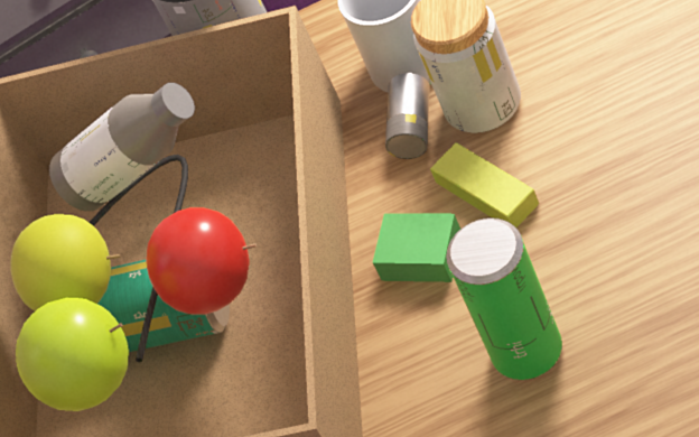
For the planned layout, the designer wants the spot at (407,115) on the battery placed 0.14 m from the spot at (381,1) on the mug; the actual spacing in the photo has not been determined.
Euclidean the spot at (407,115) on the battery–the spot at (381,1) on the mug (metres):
0.11
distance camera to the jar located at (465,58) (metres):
1.56
